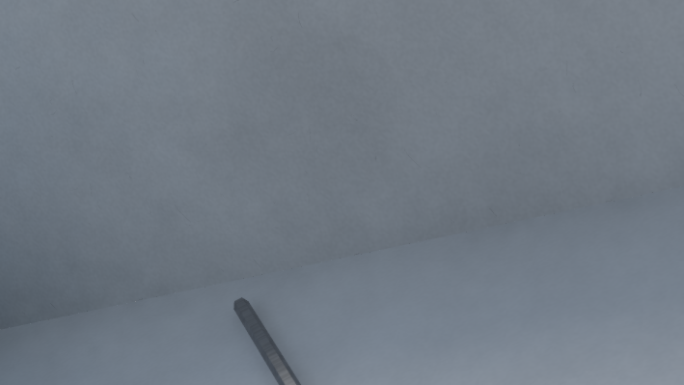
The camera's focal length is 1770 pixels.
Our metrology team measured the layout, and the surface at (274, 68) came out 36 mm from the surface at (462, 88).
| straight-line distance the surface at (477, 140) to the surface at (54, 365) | 98 mm |
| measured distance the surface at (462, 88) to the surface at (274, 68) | 36 mm |
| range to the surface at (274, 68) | 319 mm |
